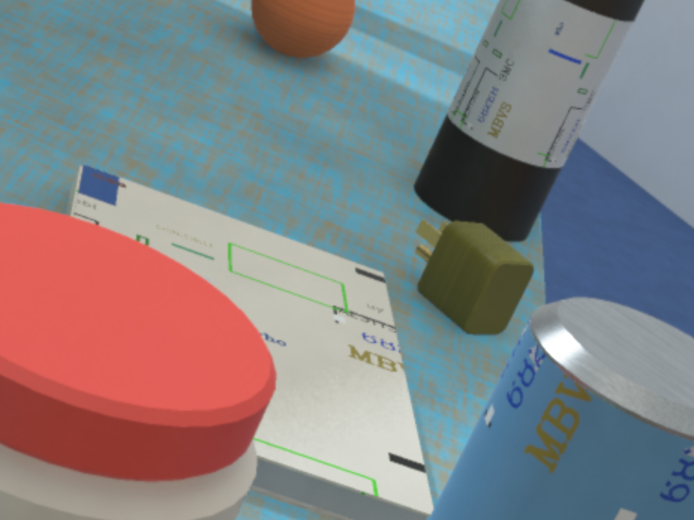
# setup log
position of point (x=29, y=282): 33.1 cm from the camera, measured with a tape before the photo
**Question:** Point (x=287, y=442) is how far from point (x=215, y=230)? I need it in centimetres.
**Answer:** 15.3 cm.

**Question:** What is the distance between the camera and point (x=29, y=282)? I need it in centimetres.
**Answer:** 33.1 cm.

